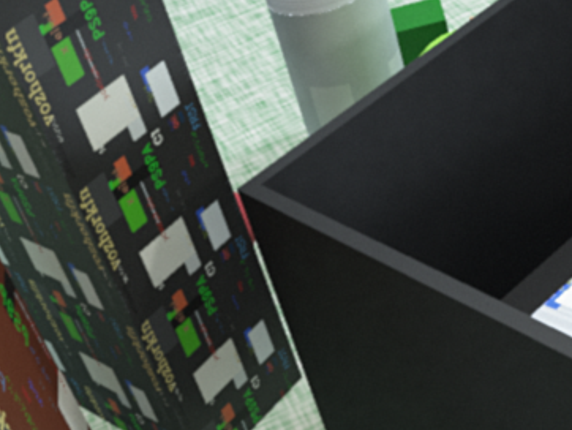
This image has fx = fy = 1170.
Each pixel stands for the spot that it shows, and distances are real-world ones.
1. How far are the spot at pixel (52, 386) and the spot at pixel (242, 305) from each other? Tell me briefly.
About 3 inches.
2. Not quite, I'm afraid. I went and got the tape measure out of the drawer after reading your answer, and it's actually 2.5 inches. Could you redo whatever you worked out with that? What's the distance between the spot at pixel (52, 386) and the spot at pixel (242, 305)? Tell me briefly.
I get 2.5 inches.
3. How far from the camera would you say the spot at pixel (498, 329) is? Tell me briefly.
That's 9.5 inches.
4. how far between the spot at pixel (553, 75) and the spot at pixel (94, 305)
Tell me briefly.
6.2 inches
